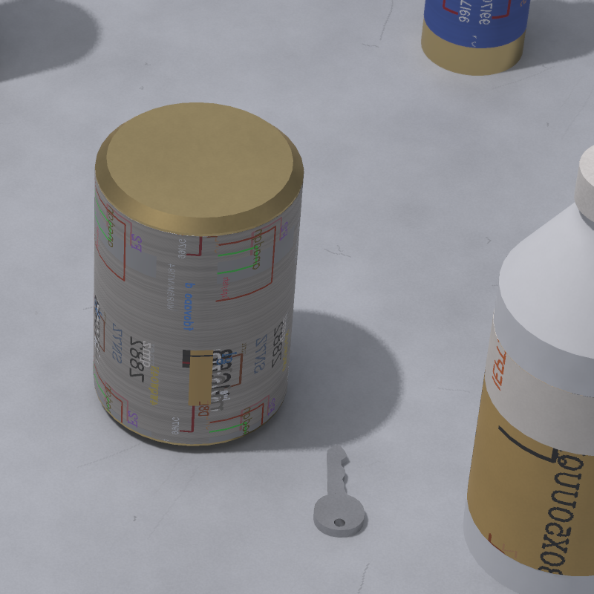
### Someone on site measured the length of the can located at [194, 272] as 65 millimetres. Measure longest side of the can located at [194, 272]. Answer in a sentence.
The stated value is 65 millimetres.

